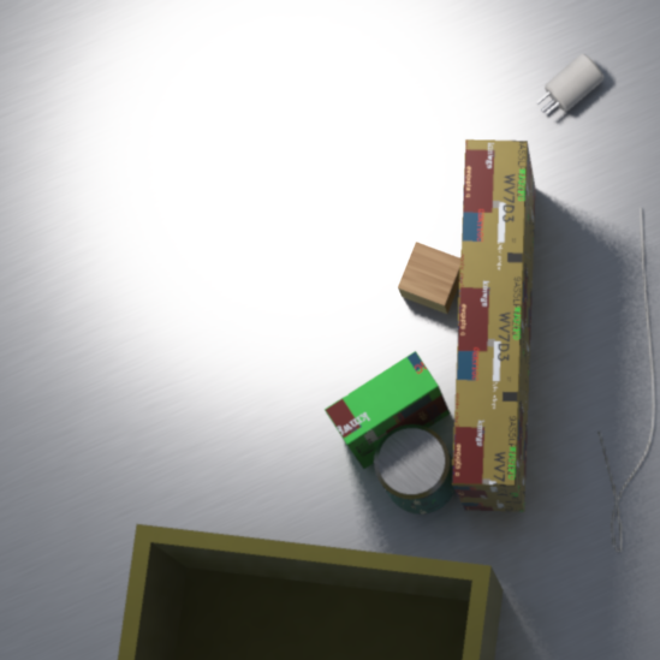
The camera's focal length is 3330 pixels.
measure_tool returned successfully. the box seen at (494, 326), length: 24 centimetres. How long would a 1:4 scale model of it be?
6 centimetres
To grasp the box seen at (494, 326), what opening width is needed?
4 centimetres
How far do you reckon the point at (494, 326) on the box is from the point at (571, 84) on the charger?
22 centimetres
